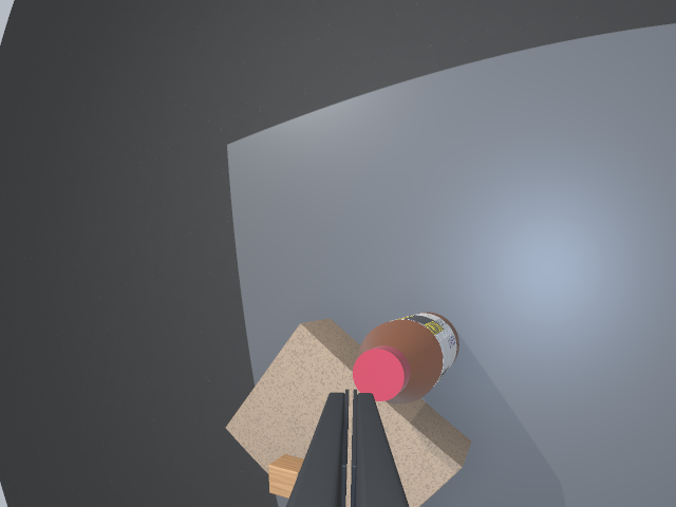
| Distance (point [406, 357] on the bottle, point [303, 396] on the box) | 12.1 cm |
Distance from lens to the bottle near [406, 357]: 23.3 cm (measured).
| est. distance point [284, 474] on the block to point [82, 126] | 264.4 cm |
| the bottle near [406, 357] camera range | 23.3 cm |
